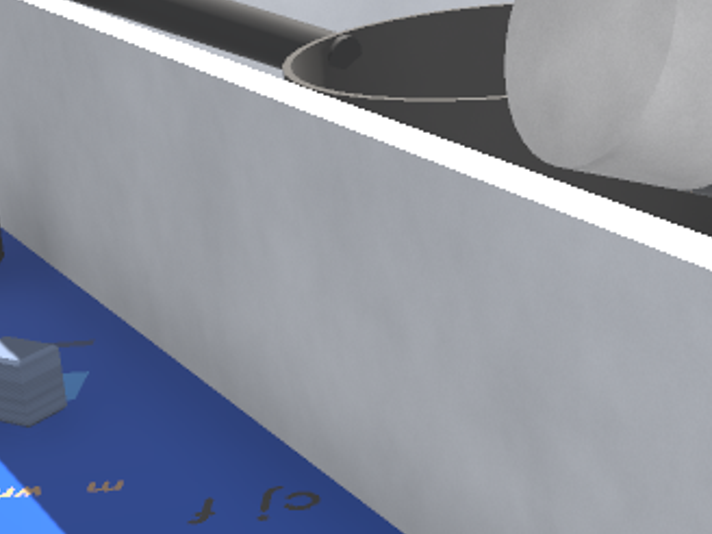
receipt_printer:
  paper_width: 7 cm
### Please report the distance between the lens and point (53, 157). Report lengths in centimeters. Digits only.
79.7

